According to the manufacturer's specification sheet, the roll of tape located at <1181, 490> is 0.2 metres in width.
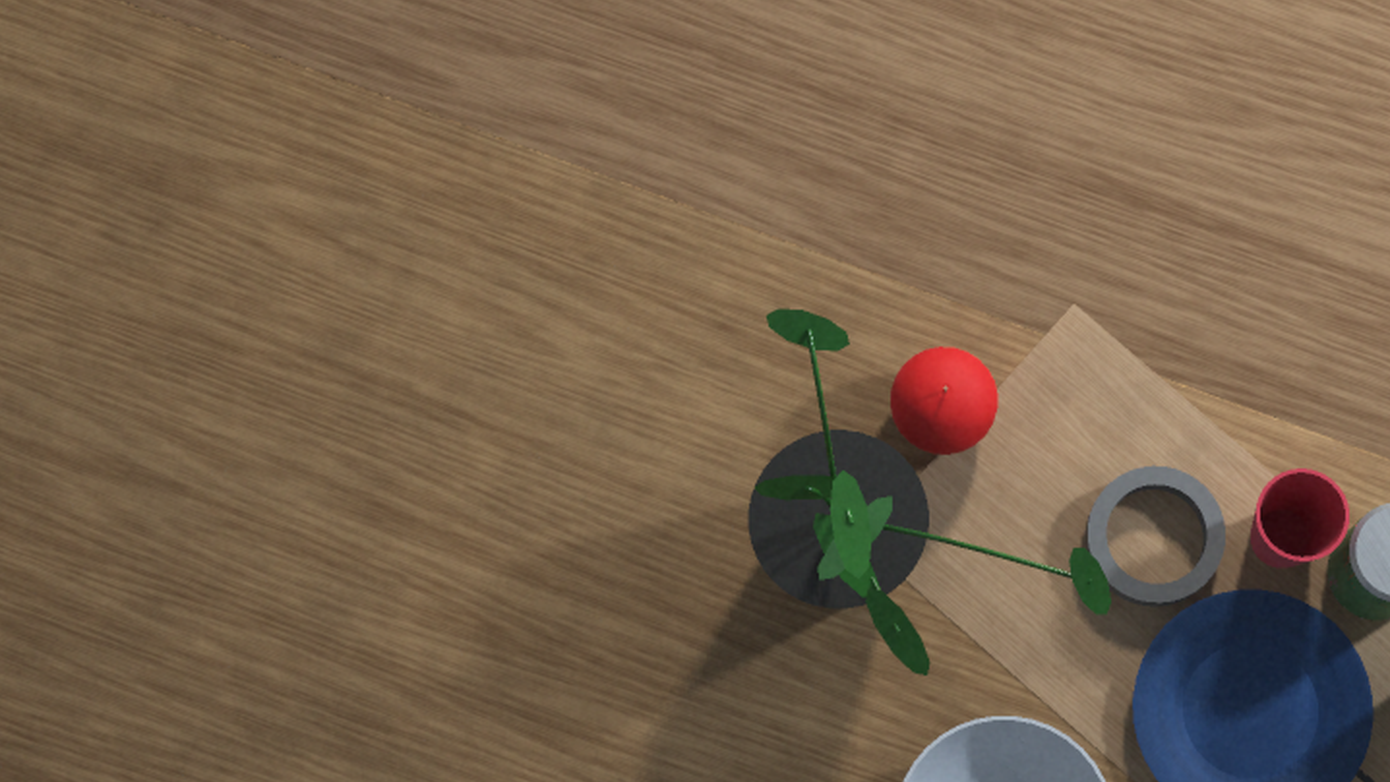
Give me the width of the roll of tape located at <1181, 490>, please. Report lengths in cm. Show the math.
True size ≈ 20.0 cm (your figure)
Answer: 20.0 cm
